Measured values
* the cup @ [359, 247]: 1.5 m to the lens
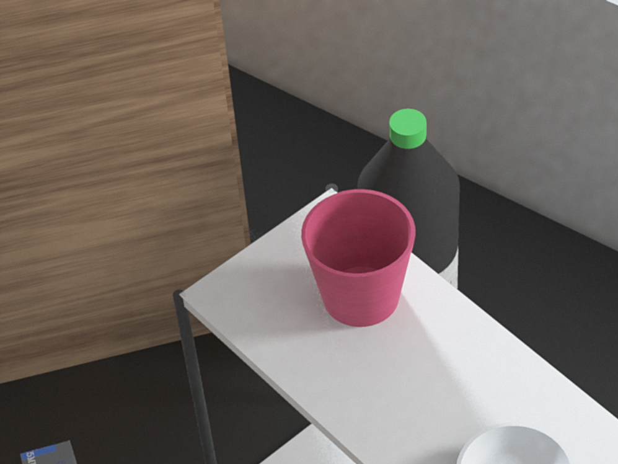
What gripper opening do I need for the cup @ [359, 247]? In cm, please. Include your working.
Distance ≈ 150.0 cm (as stated)
Endpoints: (302, 243), (406, 269)
Apparent size = √((406 - 302)² + (269 - 243)²) = 107 px
Focal length ≈ 1630 px
Physical size = distance × apparent size / focal length = 150.0 × 107 / 1630 = 9.8 cm
